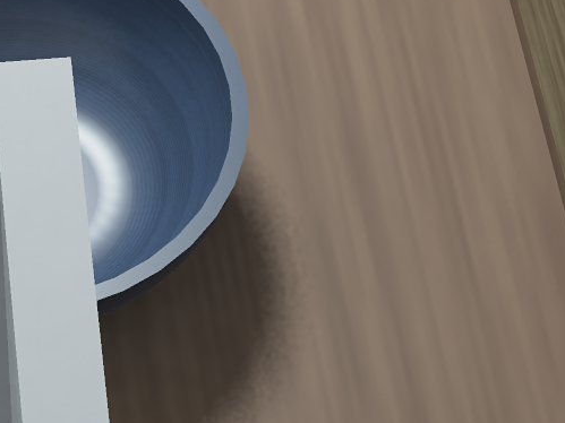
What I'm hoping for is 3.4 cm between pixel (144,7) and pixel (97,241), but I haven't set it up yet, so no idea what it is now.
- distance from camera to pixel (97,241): 61.4 cm
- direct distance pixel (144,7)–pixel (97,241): 4.4 cm
